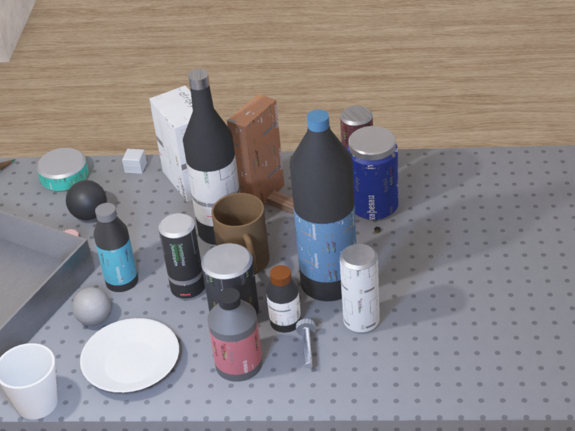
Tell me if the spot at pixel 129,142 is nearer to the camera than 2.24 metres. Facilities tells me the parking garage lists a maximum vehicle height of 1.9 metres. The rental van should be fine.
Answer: no
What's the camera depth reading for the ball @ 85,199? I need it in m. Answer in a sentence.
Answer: The ball @ 85,199 sits about 1.84 metres away.
